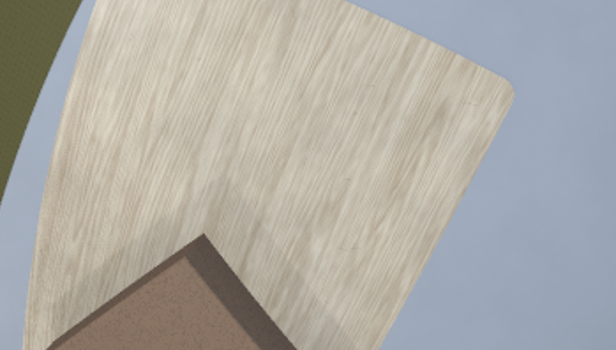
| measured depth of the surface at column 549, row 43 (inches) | 10.3 |
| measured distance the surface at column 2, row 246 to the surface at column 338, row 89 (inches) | 10.3 |
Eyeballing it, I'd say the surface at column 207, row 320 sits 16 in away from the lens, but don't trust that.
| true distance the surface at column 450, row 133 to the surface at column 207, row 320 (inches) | 6.8 |
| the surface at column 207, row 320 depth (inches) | 11.3 |
